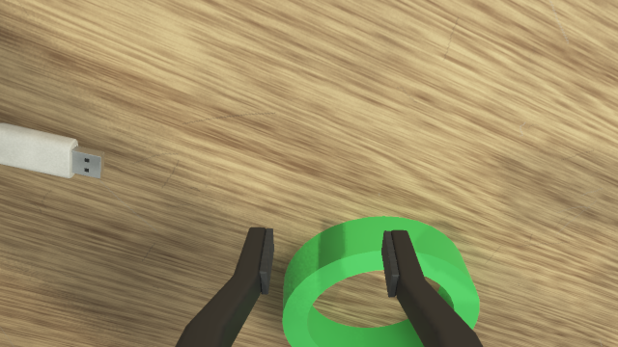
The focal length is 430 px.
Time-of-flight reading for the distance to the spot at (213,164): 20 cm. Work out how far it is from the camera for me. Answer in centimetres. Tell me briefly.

The spot at (213,164) is at a depth of 20 centimeters.

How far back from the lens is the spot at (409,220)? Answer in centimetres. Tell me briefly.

The scene depth at the spot at (409,220) is 22 centimeters.

